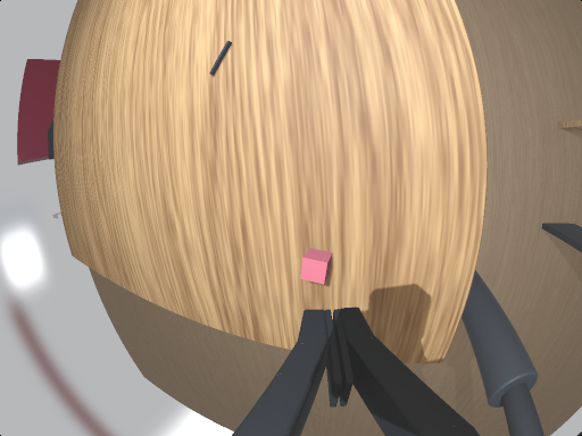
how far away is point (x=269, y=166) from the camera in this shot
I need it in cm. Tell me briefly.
I'd say 21.1 cm.

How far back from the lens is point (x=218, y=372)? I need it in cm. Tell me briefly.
Somewhere near 202.3 cm.

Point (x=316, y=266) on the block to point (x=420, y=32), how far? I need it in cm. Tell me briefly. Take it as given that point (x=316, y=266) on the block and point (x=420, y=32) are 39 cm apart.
Using the given value, 39 cm.

